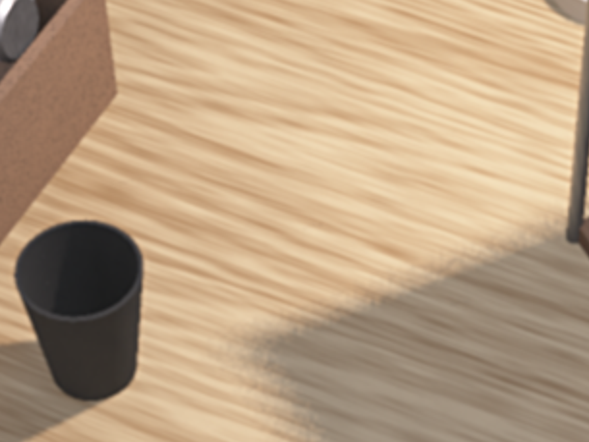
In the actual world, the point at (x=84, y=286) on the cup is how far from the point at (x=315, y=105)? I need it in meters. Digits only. 0.26
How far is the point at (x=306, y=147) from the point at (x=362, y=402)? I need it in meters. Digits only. 0.23
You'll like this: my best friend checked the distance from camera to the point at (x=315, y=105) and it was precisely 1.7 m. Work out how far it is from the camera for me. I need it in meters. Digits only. 1.7
